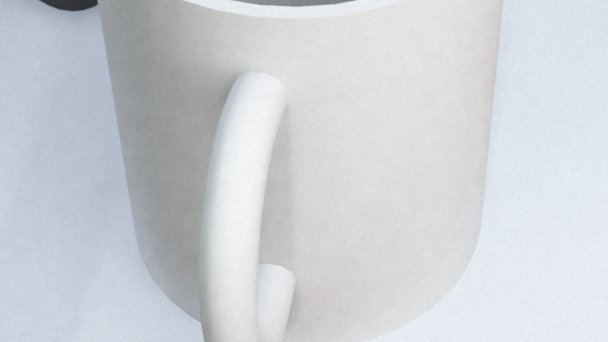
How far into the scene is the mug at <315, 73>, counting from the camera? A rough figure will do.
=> 0.26 m
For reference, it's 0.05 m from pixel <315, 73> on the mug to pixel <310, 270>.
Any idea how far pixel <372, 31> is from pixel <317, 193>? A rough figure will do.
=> 0.04 m
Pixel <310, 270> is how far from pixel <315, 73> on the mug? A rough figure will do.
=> 0.05 m
